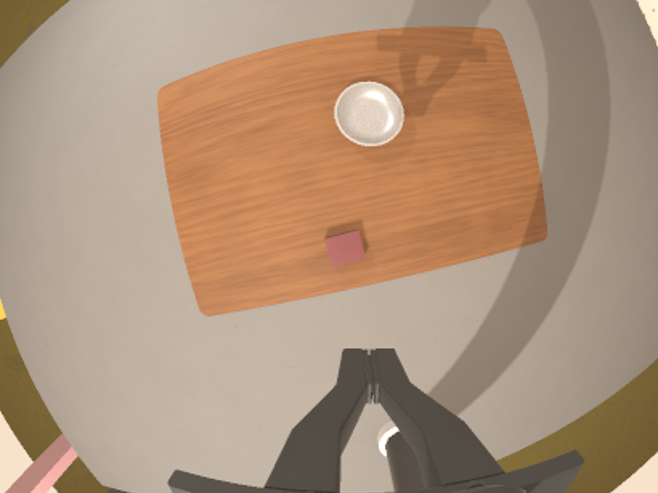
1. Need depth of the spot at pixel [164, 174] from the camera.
approximately 35.3 cm
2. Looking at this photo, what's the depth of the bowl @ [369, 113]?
approximately 33.4 cm
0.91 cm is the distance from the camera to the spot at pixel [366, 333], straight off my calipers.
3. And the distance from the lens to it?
About 38 cm, going by the photo. Is 0.91 cm a typo?
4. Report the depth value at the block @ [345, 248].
approximately 34.5 cm
